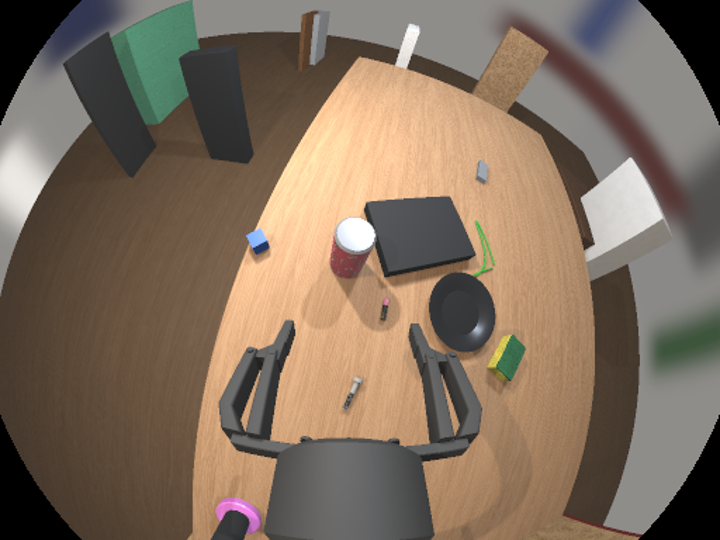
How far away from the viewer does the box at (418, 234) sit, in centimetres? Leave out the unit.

49.5

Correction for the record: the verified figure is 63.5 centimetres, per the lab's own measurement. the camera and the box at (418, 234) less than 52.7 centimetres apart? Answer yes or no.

No.

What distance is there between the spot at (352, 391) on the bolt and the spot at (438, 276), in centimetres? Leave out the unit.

37.9

